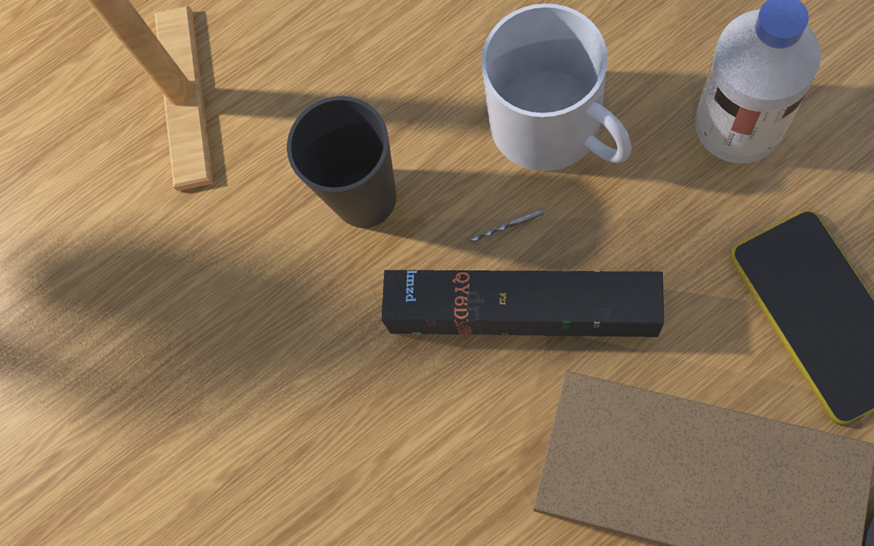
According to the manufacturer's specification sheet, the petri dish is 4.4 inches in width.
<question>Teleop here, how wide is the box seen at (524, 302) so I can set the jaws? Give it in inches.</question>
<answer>1.9 inches.</answer>
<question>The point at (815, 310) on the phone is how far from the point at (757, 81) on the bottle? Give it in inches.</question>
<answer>6.9 inches.</answer>
